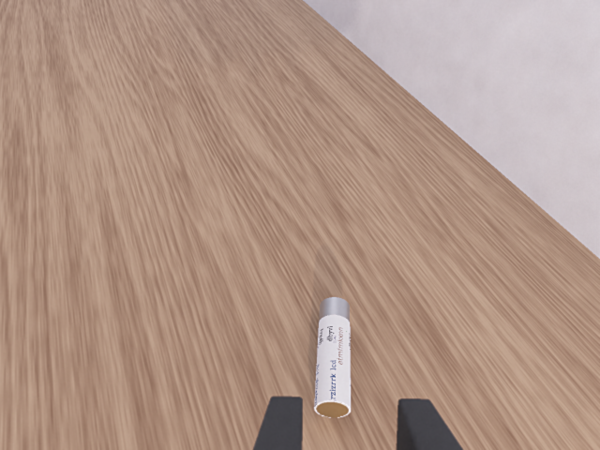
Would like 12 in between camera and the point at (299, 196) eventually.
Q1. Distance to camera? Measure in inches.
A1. 14.1

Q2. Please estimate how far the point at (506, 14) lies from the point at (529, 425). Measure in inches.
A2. 13.7

